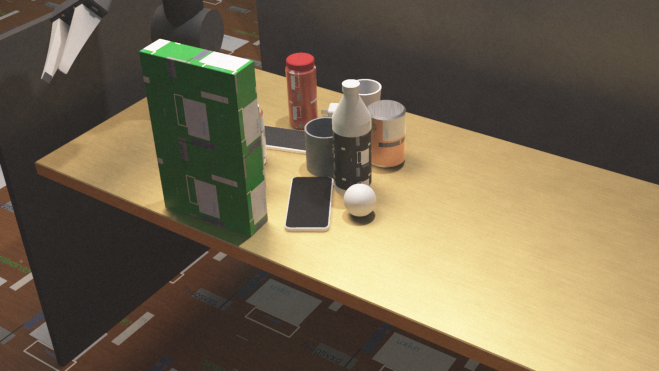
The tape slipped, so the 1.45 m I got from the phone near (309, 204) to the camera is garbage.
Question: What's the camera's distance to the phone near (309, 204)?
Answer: The camera is 1.54 m from the phone near (309, 204).

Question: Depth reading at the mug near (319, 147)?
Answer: Estimated at 1.59 m.

